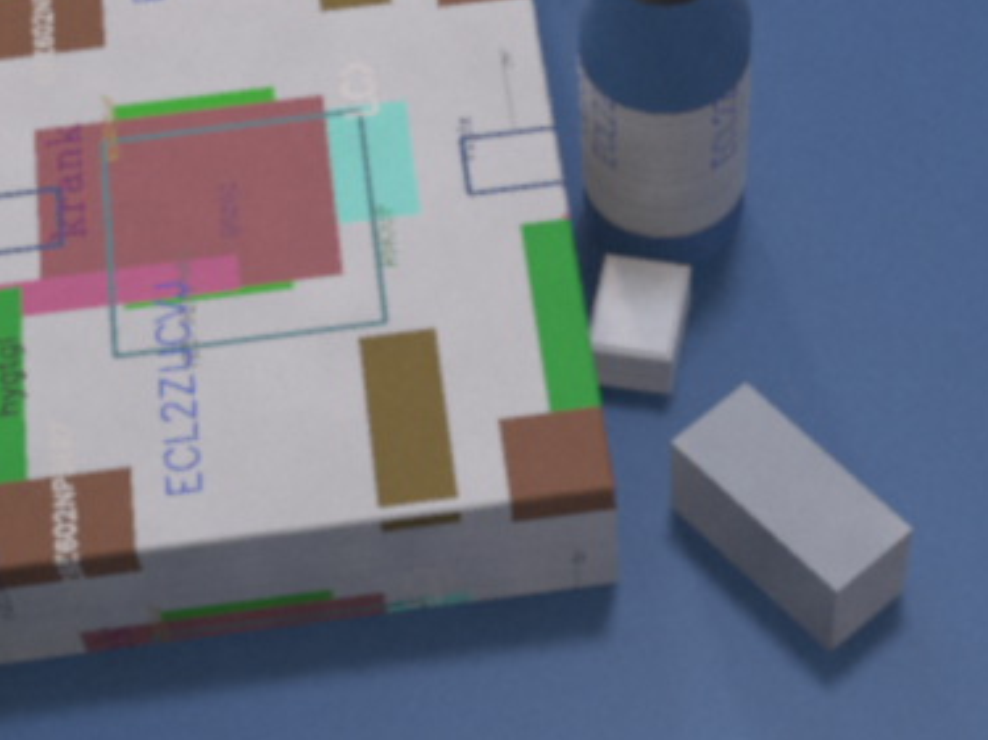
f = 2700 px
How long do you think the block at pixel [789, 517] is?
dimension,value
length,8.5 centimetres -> 8.5 centimetres.
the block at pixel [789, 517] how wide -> 4.9 centimetres.
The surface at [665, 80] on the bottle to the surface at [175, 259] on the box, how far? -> 17.1 centimetres.
